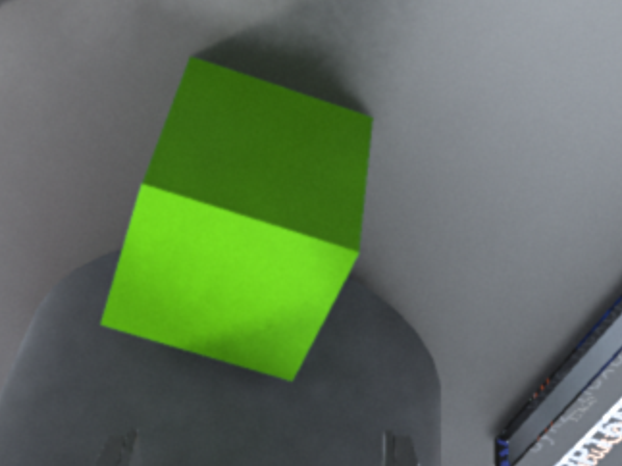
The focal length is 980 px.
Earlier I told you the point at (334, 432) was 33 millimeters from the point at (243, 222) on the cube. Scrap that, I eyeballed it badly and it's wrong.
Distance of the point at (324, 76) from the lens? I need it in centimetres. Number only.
15.1
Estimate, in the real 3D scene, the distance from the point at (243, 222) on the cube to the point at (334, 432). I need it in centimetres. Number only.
4.3
